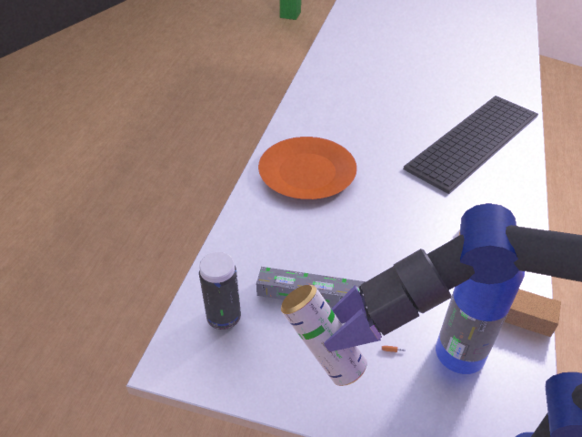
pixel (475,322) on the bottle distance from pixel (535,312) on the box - 21 centimetres
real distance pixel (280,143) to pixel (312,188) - 17 centimetres
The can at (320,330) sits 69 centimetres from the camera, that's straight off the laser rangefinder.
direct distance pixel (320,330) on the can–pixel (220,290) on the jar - 29 centimetres
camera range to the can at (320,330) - 69 centimetres
